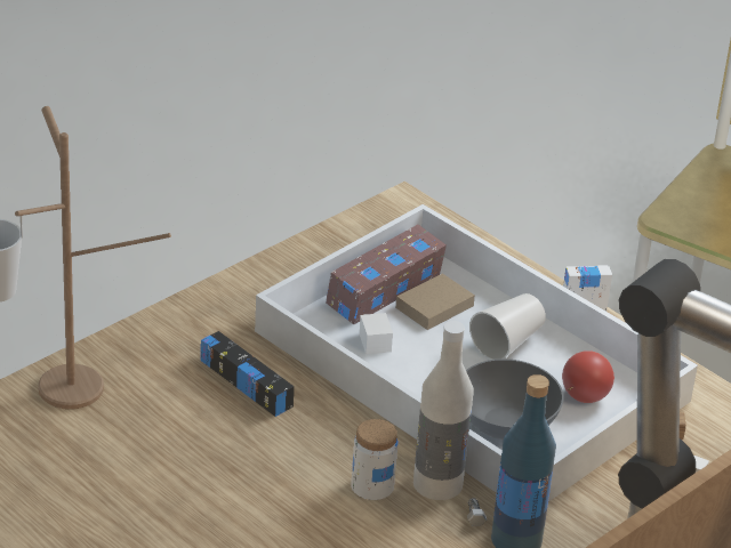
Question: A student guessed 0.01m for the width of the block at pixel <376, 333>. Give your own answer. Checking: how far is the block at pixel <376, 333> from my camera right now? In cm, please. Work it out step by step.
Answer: Real span: about 5.3 cm
Edges: (360, 334), (392, 332)
Apparent span = sqrt((392 - 360)^2 + (334 - 332)^2) = 32 px
Focal length: about 2140 px
Depth = focal length * real span / apparent span = 2140 * 5.3 / 32 = 354.4 cm
